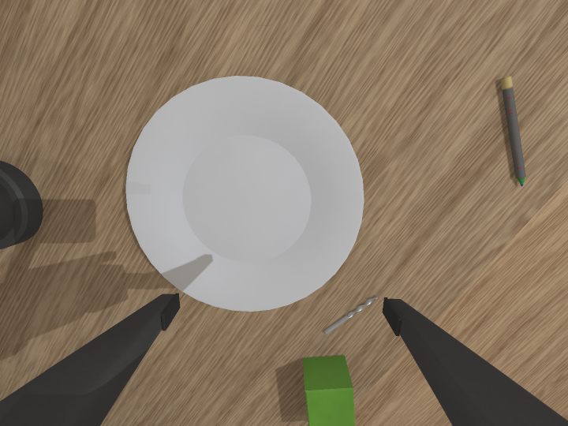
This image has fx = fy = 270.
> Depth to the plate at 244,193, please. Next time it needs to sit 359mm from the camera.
Approx. 269mm
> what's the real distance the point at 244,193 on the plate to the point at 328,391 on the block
Approx. 213mm
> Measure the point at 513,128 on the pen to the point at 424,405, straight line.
Approx. 1200mm
